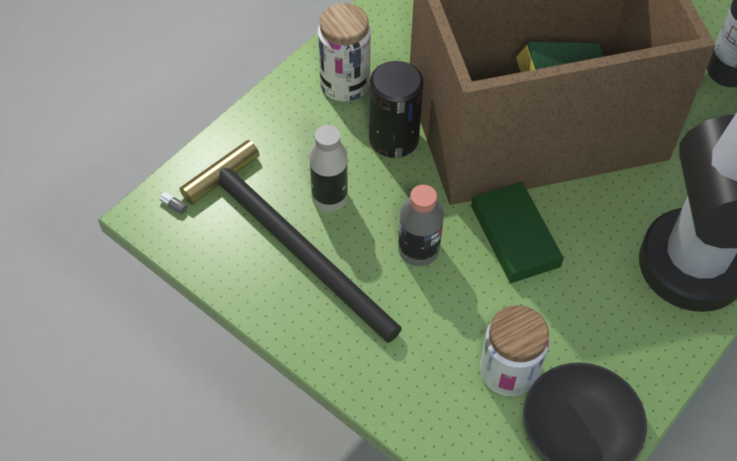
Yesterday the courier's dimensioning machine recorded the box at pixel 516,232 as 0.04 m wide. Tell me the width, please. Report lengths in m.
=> 0.04
